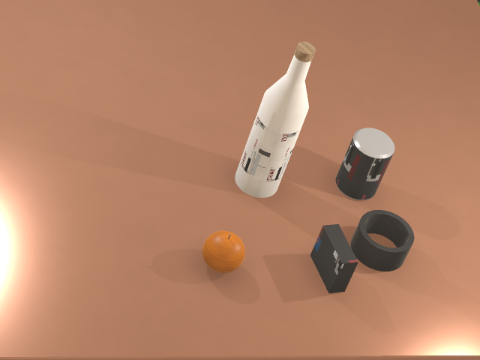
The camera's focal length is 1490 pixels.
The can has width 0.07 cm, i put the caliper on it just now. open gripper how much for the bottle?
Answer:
0.07 meters.
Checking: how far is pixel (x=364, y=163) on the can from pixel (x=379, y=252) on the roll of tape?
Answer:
0.17 meters.
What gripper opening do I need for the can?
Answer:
It looks closer to 0.07 meters, so I'd double-check that 0.07 cm.
